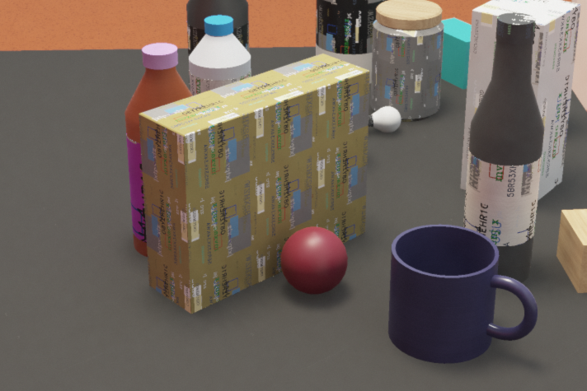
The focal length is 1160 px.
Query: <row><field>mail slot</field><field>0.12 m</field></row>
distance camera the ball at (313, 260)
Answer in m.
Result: approx. 0.951 m
